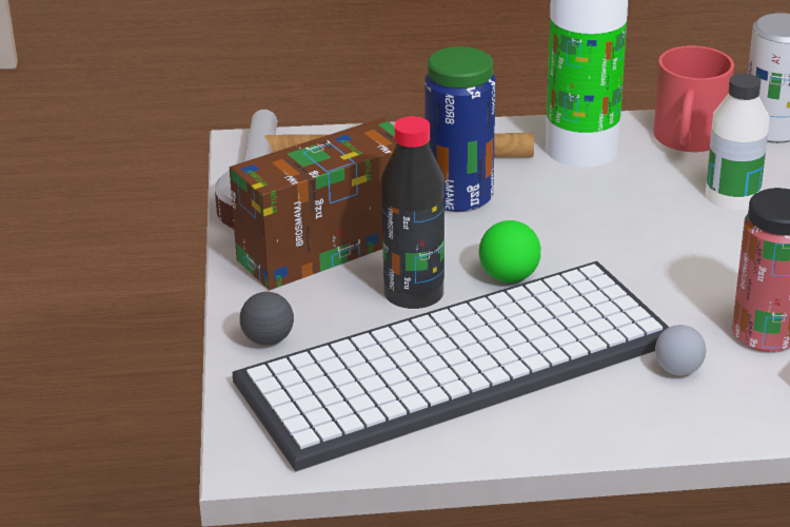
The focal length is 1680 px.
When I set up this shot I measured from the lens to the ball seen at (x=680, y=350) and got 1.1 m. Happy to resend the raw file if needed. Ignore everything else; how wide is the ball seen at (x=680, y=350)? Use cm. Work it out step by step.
Distance = 110.0 cm (from the question)
Opposite edges: (663, 332), (698, 367)
Size in the image = √((698 − 663)² + (367 − 332)²) = 49 px
Actual size = distance × size in the image ÷ focal length = 110.0 × 49 ÷ 1680 = 3.2 cm
